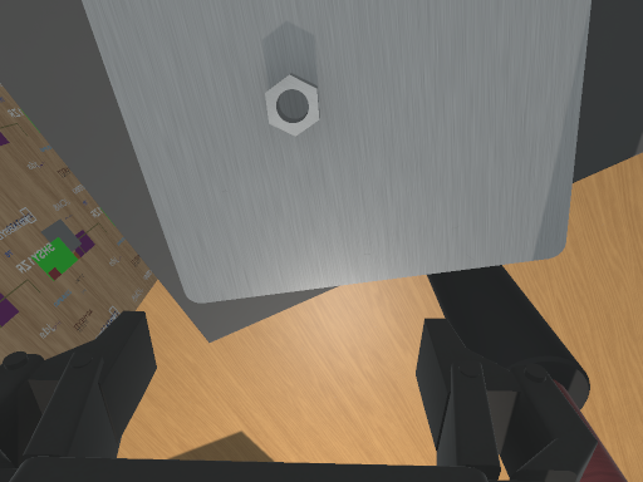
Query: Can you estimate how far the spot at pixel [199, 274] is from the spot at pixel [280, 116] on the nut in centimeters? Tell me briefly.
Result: About 14.4 centimeters, straight-line.
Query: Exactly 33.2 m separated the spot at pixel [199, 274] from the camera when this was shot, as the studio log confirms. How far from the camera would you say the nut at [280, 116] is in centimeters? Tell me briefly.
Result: I'd say 26.5 centimeters.
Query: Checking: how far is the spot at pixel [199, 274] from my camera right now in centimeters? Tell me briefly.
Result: It looks closer to 33.2 centimeters, so I'd double-check that 33.2 m.
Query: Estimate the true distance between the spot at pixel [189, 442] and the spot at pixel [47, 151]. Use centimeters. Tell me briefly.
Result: The distance is about 148.4 centimeters.
